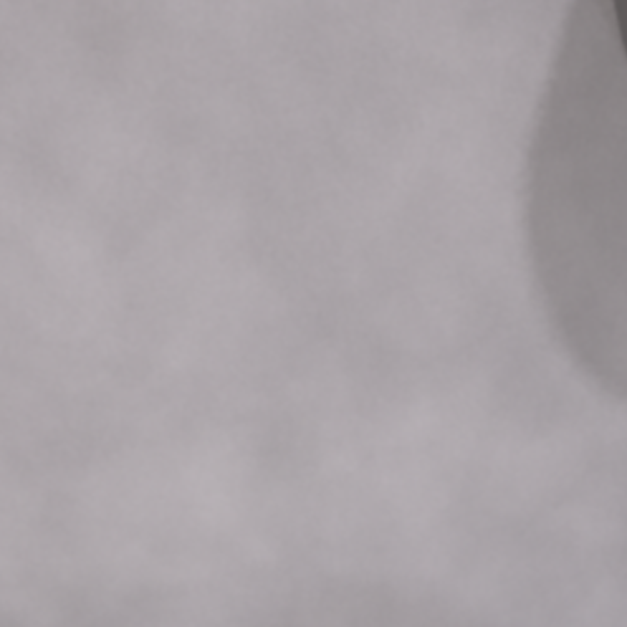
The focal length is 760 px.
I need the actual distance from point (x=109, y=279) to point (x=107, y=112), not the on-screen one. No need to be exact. 0.03 m
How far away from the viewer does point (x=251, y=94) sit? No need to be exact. 0.16 m
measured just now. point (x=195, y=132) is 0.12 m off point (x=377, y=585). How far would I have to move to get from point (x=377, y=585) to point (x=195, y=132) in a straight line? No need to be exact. 0.12 m
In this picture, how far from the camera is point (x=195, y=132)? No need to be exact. 0.17 m
